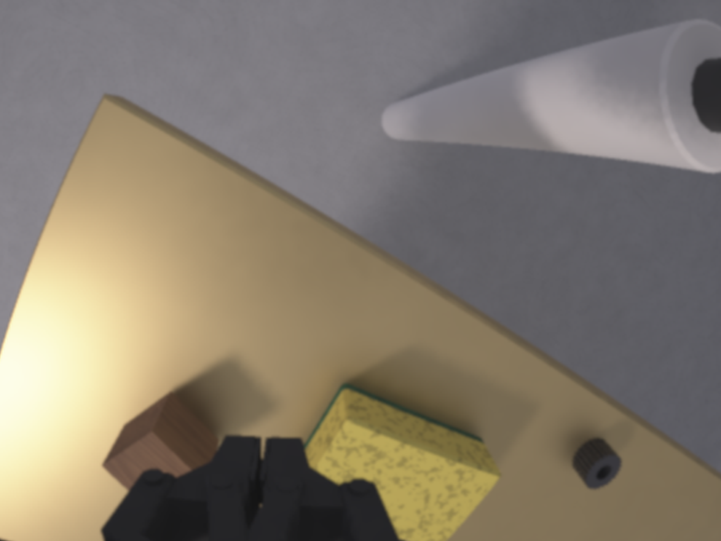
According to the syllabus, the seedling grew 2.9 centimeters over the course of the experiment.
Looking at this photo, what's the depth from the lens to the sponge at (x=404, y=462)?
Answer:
23.3 centimeters
